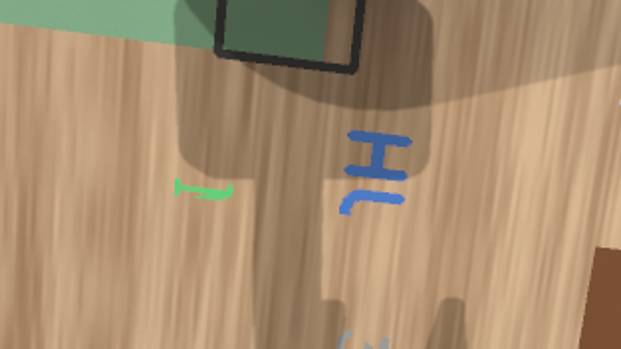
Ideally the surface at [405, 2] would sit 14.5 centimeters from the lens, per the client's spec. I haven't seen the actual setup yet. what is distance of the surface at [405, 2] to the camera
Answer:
Depth: 19.1 centimeters.
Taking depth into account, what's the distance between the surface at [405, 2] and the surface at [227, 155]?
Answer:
Straight line: 5.3 centimeters.
